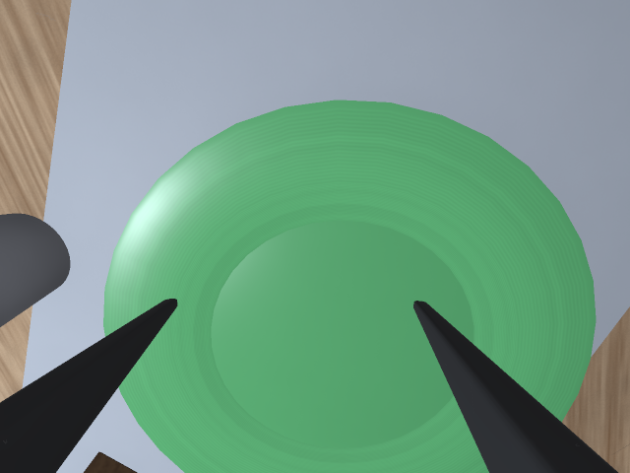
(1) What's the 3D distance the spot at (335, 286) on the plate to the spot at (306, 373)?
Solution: 5.9 cm
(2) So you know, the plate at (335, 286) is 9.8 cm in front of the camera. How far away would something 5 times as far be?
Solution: 49 cm
